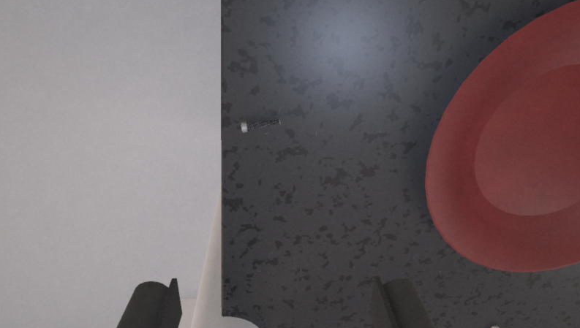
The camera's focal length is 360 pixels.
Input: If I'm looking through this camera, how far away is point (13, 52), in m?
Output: 0.978 m
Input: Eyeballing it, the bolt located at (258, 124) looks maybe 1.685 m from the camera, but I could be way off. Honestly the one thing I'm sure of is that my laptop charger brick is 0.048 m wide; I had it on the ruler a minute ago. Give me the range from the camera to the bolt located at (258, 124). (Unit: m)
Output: 0.297 m
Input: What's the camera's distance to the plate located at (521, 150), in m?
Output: 0.33 m
